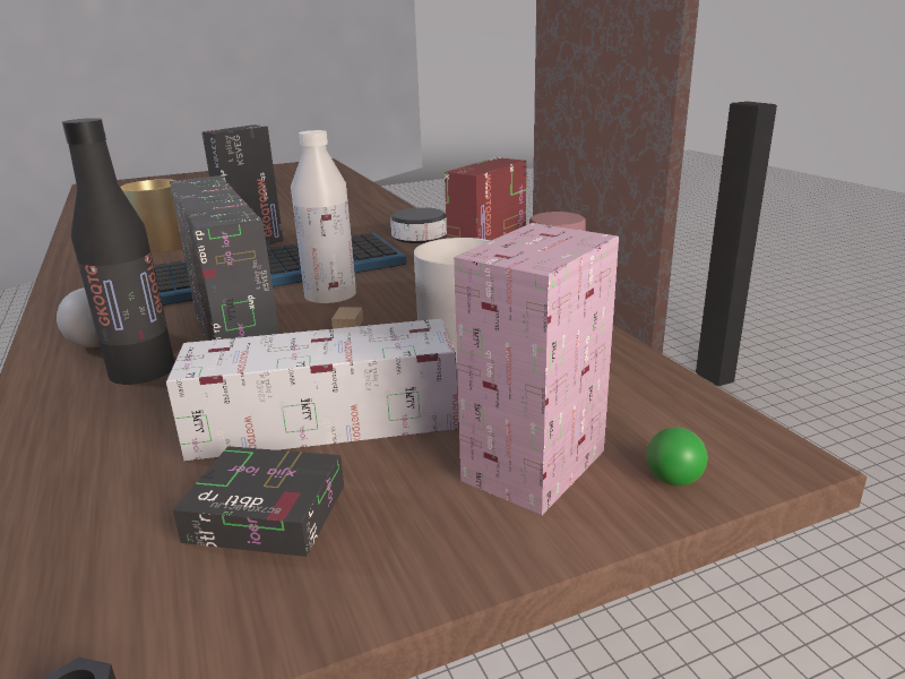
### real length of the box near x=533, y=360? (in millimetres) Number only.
187

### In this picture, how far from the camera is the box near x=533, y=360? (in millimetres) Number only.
411

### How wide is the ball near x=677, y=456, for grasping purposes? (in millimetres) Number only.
39

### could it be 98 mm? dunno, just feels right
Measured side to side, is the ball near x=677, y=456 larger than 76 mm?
no

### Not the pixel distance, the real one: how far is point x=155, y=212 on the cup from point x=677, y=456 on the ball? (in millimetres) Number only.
833

